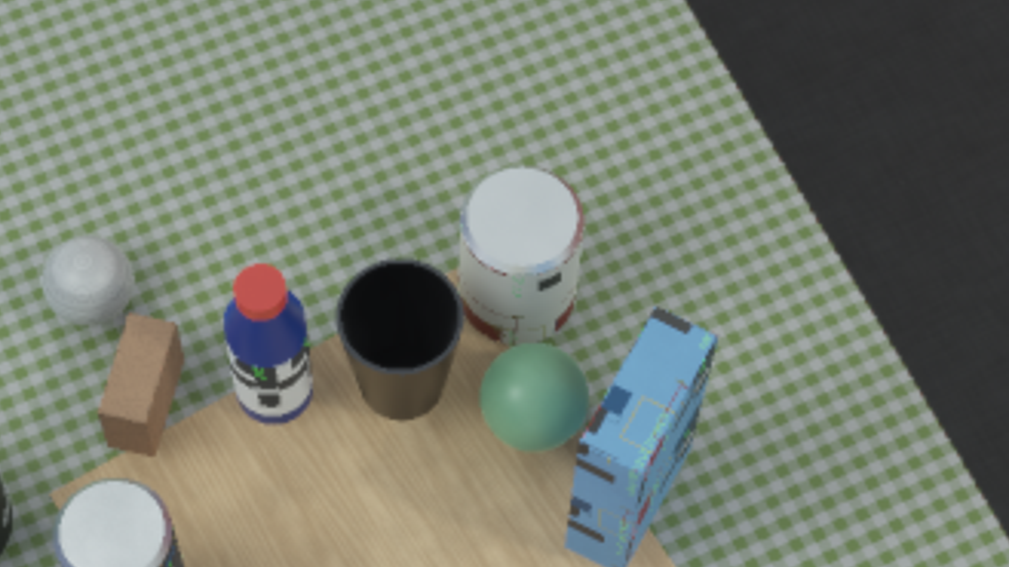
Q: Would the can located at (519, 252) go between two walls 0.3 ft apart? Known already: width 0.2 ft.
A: yes
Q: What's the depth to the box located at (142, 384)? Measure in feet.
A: 4.3
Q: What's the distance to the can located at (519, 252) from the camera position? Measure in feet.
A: 4.3
